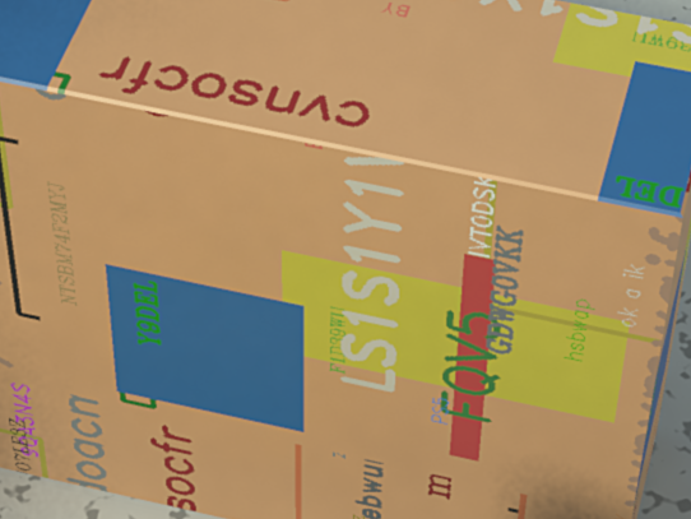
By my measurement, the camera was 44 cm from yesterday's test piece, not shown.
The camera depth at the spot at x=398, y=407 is 65.4 cm.
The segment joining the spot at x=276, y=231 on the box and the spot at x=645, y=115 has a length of 9.8 cm.
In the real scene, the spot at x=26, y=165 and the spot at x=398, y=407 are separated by 12.1 cm, point to point.
